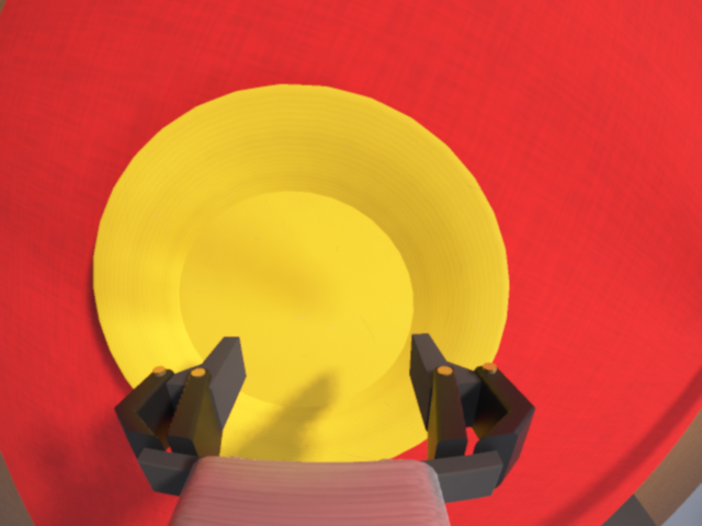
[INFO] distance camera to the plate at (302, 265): 0.154 m
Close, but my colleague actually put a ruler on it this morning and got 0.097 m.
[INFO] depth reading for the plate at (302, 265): 0.097 m
